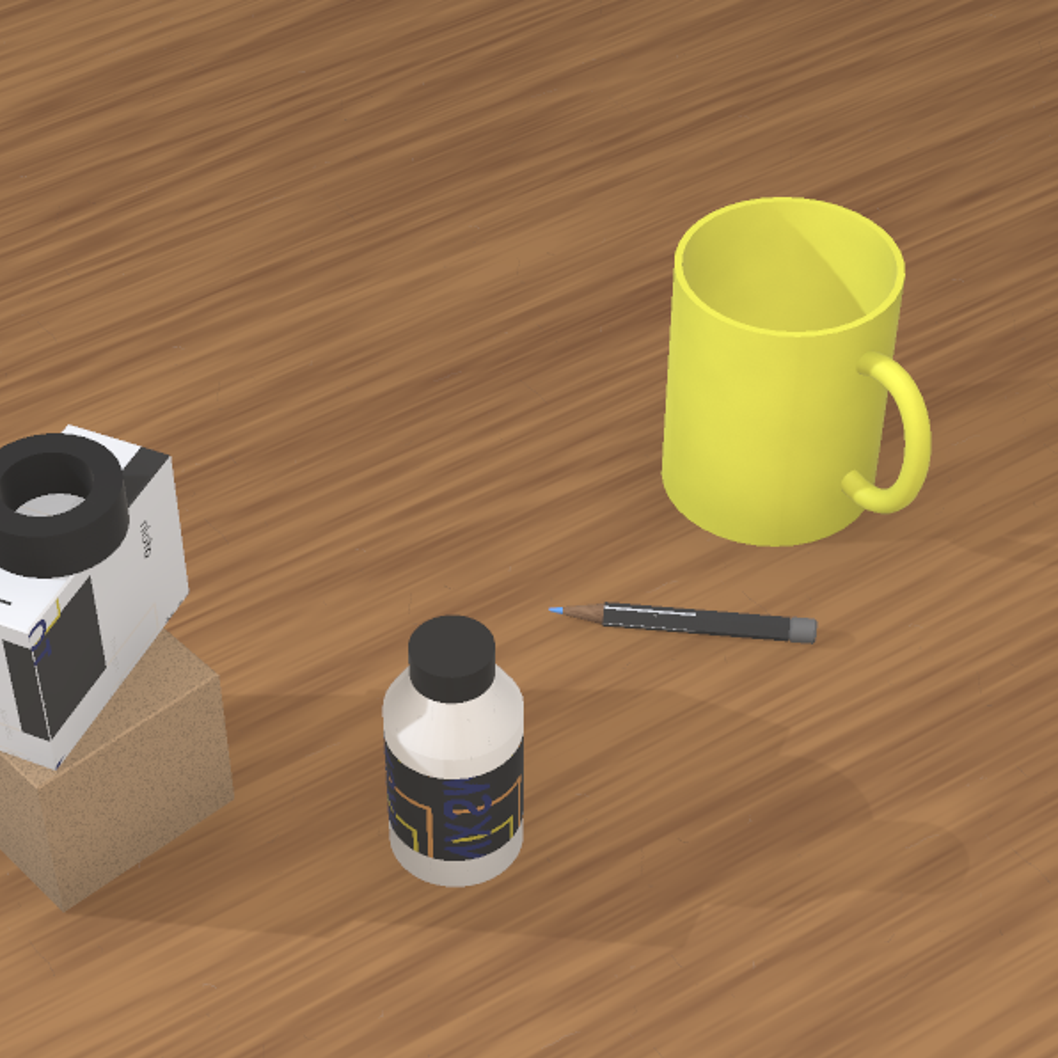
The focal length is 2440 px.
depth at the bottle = 84 centimetres
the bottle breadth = 5 centimetres
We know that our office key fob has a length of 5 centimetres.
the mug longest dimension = 14 centimetres
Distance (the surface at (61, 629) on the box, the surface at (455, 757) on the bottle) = 14 centimetres
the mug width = 10 centimetres
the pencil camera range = 97 centimetres
